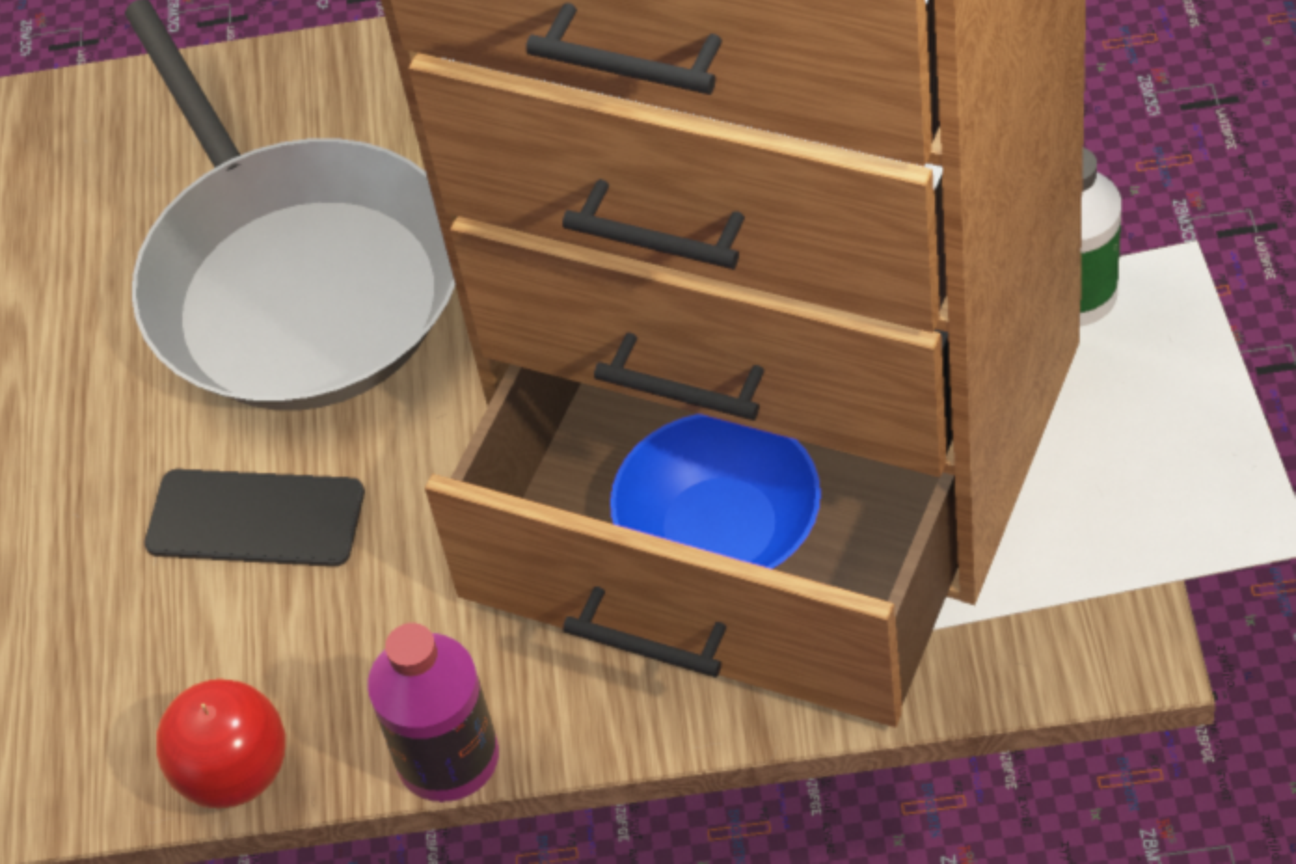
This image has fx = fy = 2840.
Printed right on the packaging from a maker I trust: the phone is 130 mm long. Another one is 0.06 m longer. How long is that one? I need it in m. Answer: 0.19 m.
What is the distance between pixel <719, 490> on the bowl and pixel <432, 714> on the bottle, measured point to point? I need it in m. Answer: Approx. 0.25 m.
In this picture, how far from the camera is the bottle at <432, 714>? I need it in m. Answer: Approx. 1.55 m.
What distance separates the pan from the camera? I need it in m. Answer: Approx. 1.88 m.
